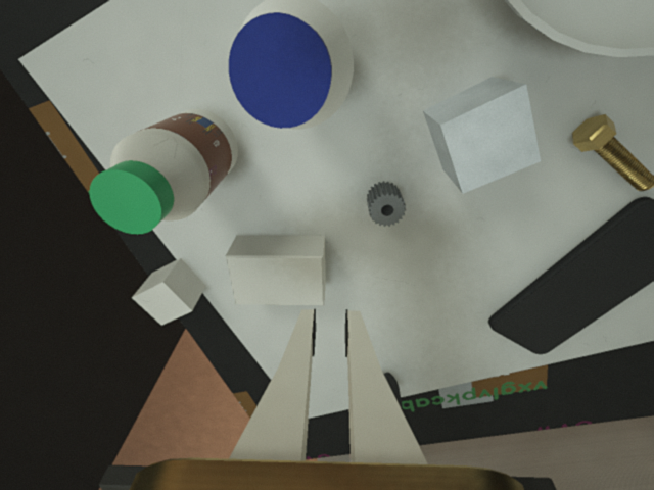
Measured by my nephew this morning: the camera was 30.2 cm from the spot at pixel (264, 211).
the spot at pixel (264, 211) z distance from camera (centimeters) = 30.2
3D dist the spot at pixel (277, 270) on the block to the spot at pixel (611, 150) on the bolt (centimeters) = 27.5
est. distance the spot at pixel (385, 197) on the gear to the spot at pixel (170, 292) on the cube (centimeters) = 21.1
